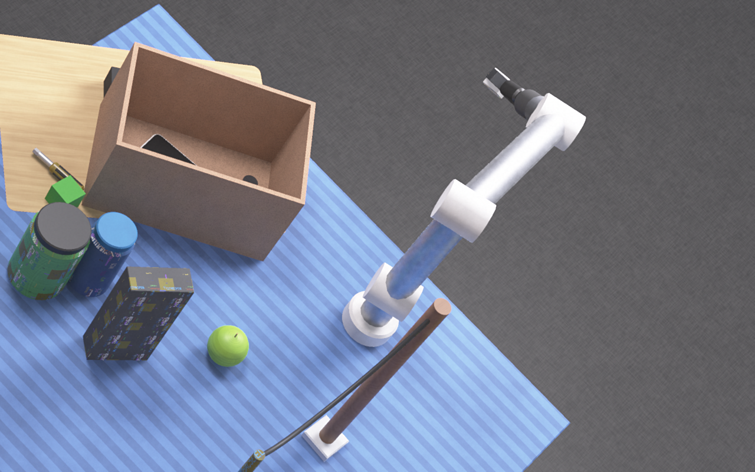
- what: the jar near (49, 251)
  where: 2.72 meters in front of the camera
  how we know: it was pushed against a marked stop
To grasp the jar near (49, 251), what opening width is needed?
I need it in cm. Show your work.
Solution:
Distance from the camera ~ 272.0 cm (from the question)
Opposite edges: (23, 235), (76, 266)
Apparent span = sqrt((76 - 23)**2 + (266 - 235)**2) = 61 px
Focal length ~ 2040 px
Physical span = distance from the camera * apparent span / focal length = 272.0 * 61 / 2040 = 8.1 cm
